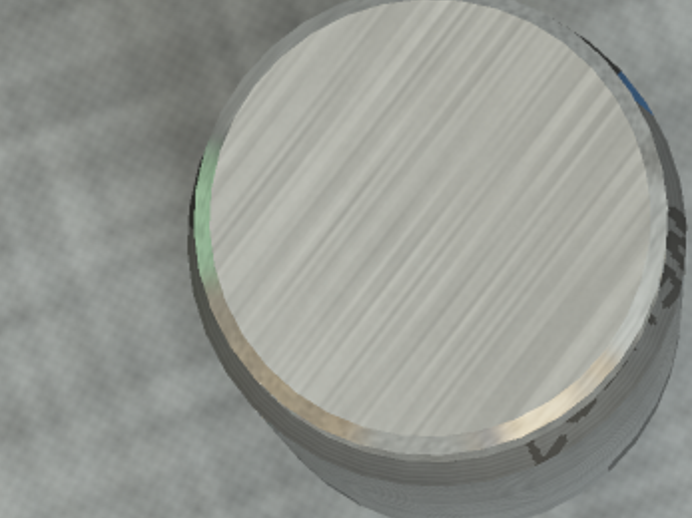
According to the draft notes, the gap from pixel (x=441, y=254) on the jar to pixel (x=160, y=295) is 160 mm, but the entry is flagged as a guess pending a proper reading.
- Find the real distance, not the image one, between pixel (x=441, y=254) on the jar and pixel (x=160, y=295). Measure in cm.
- About 11.7 cm apart.
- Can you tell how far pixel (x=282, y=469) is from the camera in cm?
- Approximately 68.2 cm.
